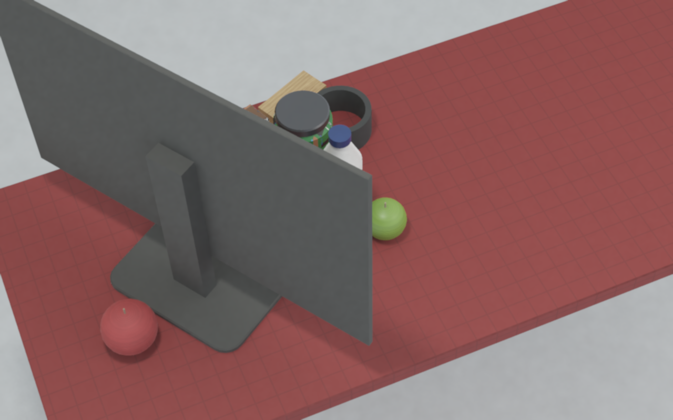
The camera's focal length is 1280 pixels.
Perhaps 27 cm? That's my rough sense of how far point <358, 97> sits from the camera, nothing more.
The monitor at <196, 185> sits 157 cm from the camera.
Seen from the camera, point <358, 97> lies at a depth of 190 cm.
